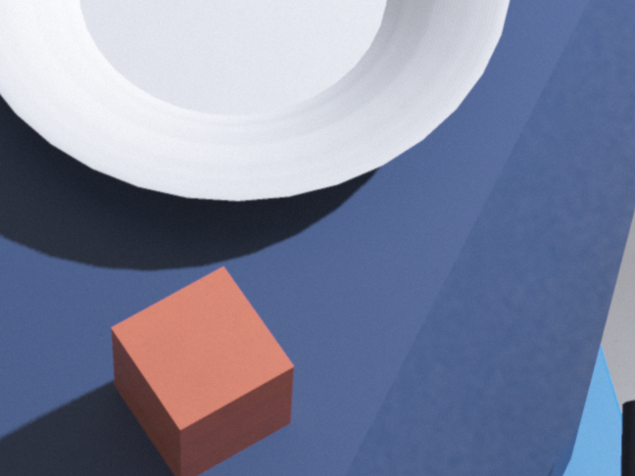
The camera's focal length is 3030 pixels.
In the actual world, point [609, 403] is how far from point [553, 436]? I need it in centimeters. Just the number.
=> 16.9
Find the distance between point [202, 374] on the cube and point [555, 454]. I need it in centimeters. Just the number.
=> 64.8
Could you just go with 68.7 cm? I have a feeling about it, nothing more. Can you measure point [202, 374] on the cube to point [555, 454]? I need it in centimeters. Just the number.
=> 64.8
